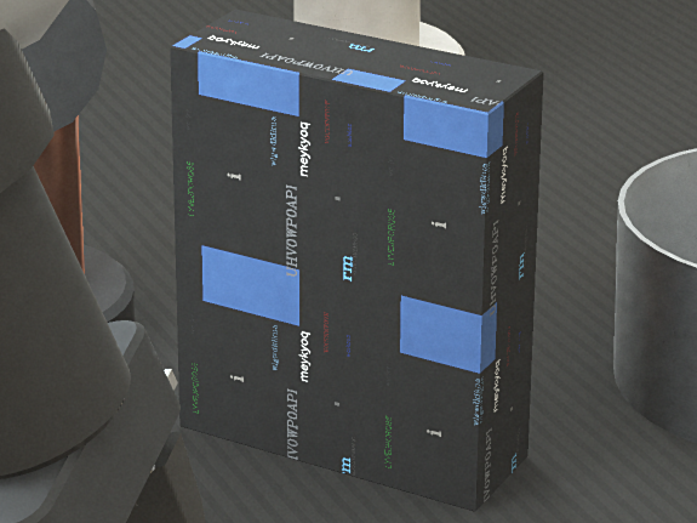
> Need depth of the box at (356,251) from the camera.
112.2cm
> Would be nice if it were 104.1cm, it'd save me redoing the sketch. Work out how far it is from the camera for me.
112.2cm
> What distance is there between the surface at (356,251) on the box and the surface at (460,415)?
8.9cm
